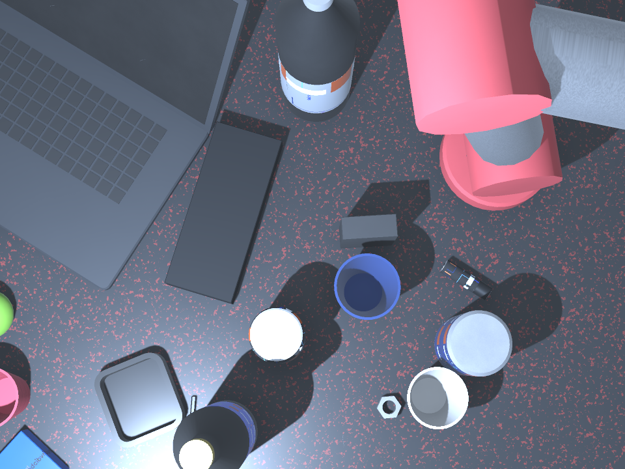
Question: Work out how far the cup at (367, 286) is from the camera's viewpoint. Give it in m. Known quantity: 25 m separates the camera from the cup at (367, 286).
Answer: Roughly 1.128 m. The 25 m figure must have the wrong number or unit.

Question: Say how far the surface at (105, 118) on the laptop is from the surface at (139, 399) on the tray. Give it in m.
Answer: It comes to 0.356 m.

